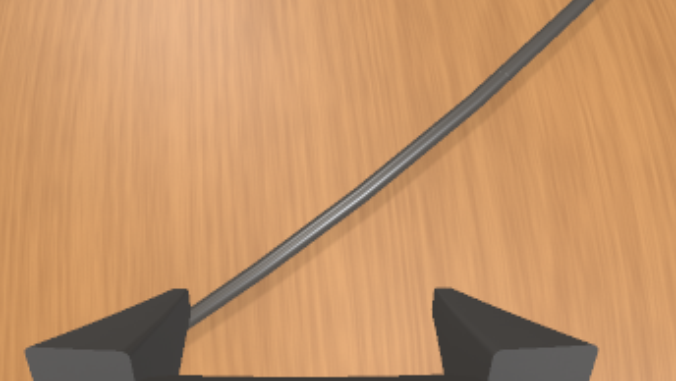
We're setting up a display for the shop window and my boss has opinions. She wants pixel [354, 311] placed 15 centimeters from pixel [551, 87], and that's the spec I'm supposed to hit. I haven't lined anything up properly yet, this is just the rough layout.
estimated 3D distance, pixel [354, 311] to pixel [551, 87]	11 centimeters.
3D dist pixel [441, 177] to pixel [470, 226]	2 centimeters.
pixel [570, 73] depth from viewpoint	21 centimeters.
